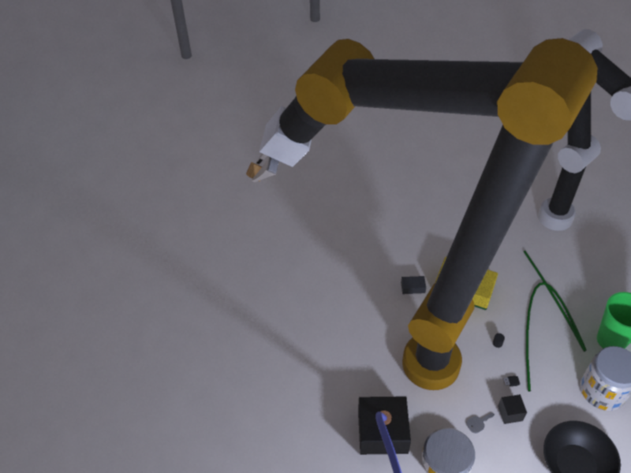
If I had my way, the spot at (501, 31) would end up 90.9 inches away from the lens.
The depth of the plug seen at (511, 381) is 50.9 inches.
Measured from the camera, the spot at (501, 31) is 77.6 inches away.
